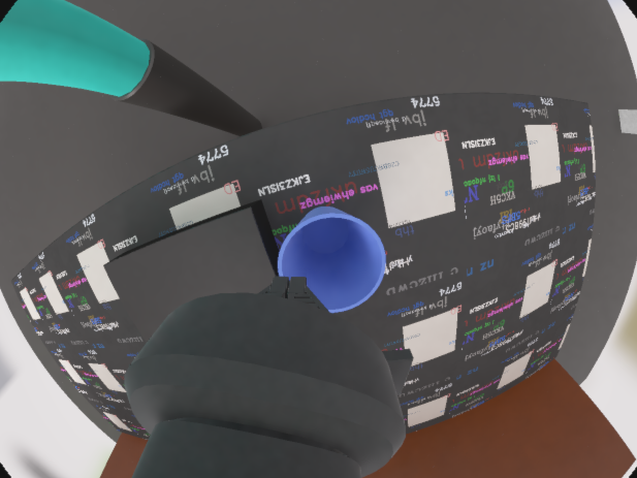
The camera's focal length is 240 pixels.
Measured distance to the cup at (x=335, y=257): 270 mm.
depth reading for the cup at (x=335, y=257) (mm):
270
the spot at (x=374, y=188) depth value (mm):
264
